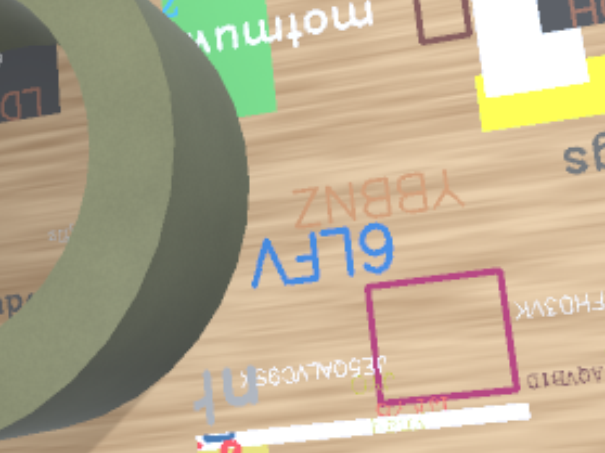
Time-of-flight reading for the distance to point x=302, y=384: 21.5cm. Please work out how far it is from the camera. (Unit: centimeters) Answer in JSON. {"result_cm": 21.5}
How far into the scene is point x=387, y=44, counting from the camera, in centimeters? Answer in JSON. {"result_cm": 21.9}
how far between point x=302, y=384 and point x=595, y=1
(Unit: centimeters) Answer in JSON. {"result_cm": 10.6}
